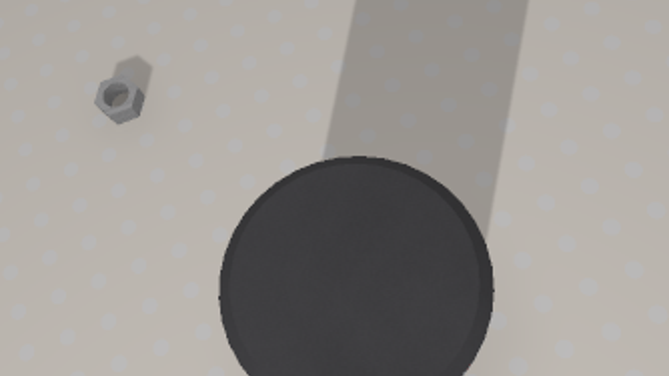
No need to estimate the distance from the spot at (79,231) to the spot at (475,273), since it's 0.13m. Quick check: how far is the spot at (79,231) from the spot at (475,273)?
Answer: 0.13m
